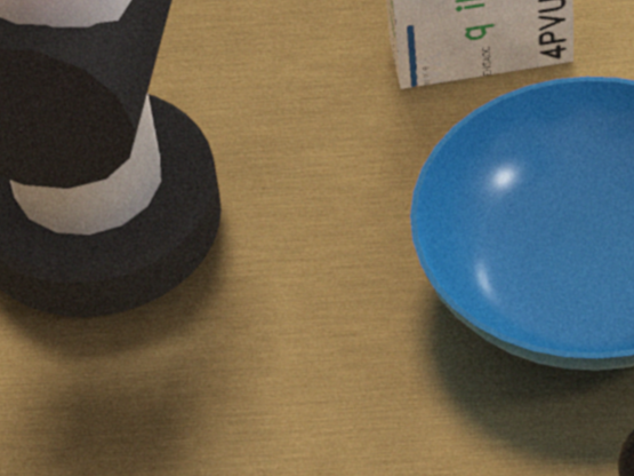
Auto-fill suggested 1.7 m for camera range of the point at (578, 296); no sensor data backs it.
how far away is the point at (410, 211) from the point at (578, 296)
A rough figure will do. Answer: 0.1 m.
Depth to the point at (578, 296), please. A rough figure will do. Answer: 1.3 m.
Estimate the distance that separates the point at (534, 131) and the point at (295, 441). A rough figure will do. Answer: 0.2 m.
